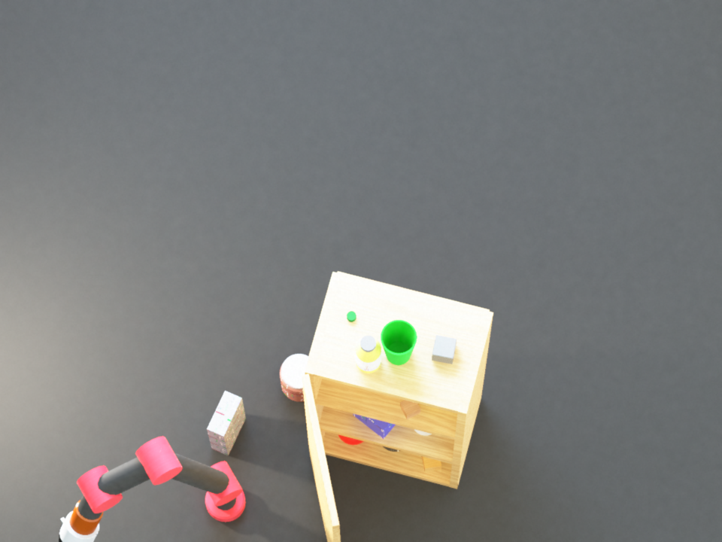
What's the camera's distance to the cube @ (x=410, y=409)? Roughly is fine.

around 5.2 m

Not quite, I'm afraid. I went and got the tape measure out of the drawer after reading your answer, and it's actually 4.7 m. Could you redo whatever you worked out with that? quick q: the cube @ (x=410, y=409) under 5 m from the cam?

yes

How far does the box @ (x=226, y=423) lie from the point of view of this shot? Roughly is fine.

around 5 m

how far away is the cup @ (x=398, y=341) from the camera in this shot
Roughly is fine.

around 4.6 m

